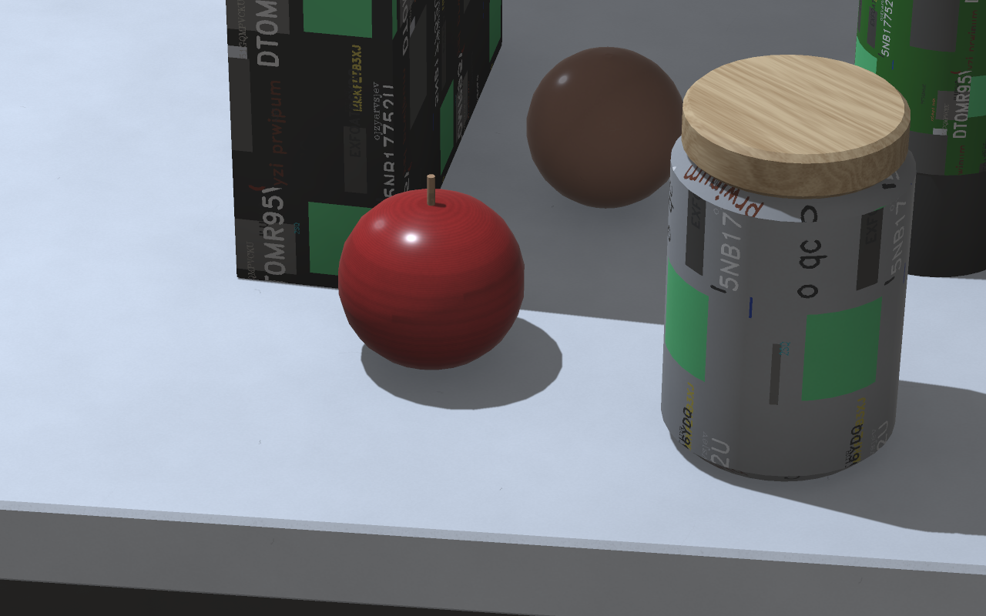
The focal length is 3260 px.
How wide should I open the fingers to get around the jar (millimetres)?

73 mm

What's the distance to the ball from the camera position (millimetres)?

1121 mm

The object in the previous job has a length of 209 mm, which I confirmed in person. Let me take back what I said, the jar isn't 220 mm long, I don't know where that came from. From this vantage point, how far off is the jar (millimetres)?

964 mm

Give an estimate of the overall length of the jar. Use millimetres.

131 mm

